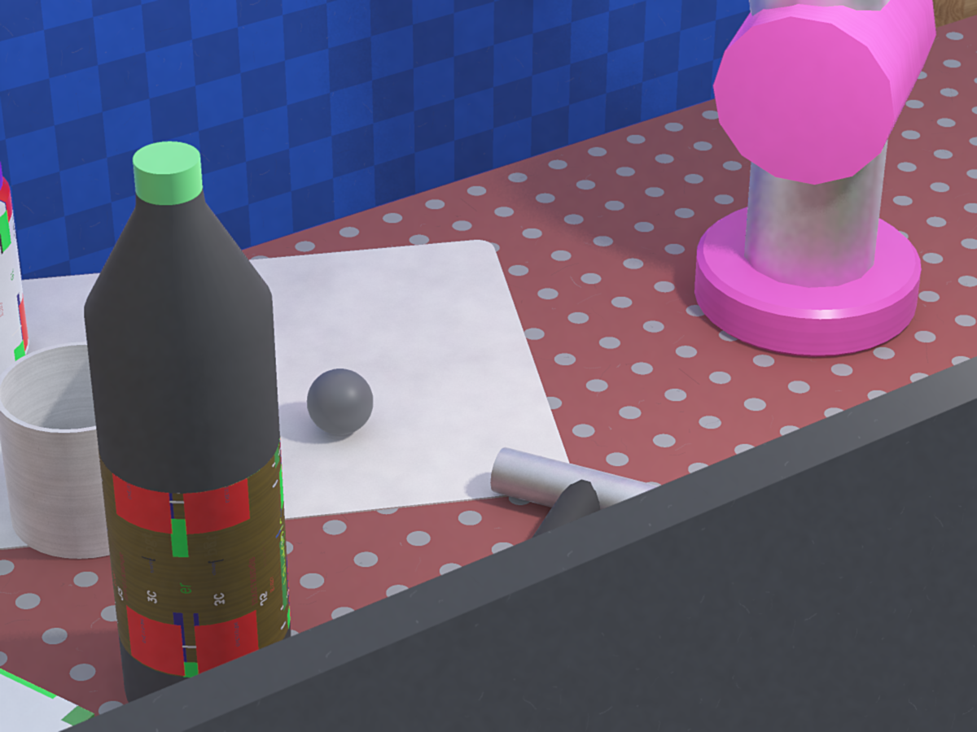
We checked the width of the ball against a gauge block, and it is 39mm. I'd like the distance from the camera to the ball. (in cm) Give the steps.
True size ≈ 3.9 cm (from the question)
Endpoints: (307, 401), (373, 401)
Size in pixels = 373 − 307 = 66 px
Focal length ≈ 2370 px
Depth = focal length × true size / size in pixels = 2370 × 3.9 / 66 = 140.0 cm
